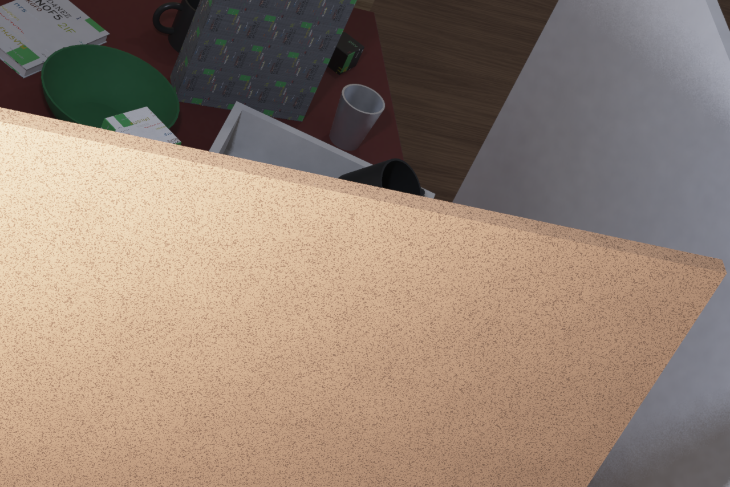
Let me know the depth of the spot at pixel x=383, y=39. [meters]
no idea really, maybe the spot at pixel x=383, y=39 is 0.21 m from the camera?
4.75 m
